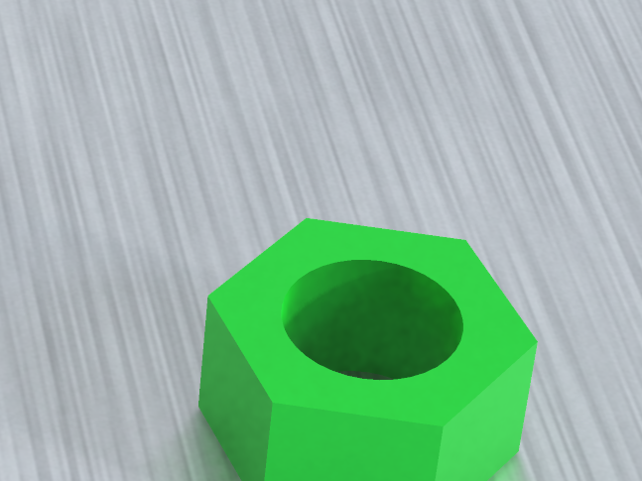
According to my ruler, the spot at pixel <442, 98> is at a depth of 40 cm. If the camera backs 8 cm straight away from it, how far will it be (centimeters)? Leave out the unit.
48
